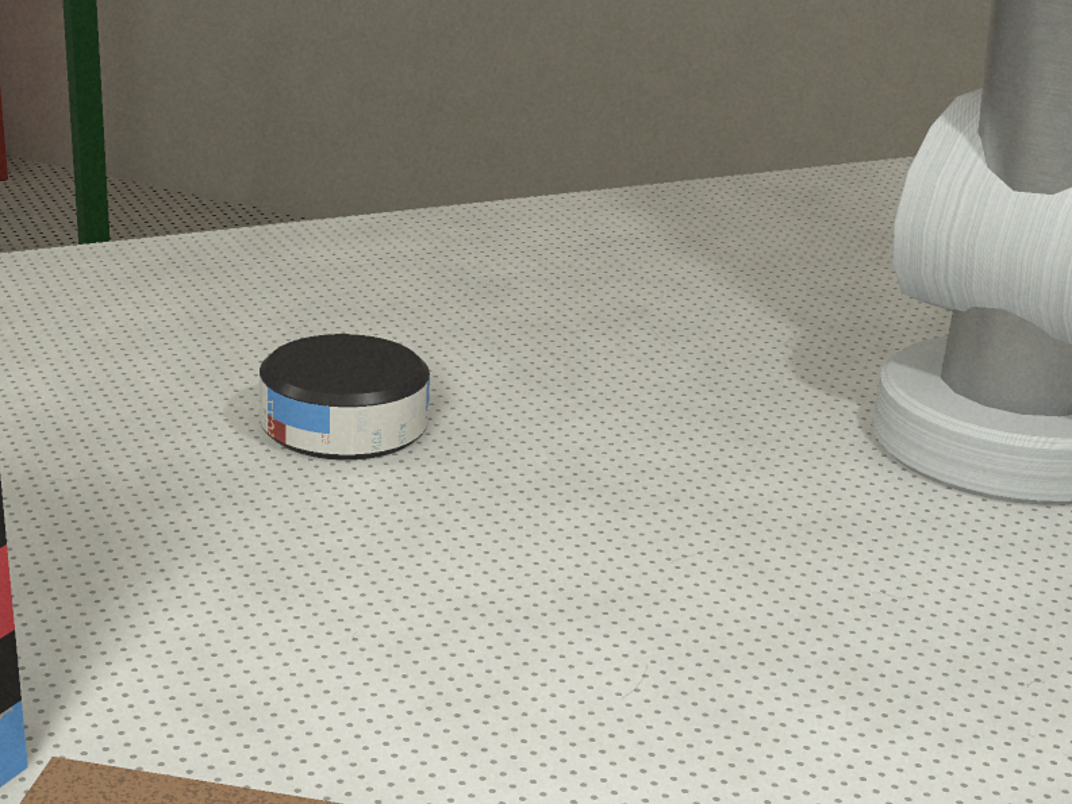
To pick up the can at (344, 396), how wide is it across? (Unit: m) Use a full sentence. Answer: The span of the can at (344, 396) from edge to edge is 0.082m.
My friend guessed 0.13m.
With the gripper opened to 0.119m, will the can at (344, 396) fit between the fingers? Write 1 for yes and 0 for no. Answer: 1
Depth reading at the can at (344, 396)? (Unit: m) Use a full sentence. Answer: The can at (344, 396) has a depth from the camera of 0.883m.
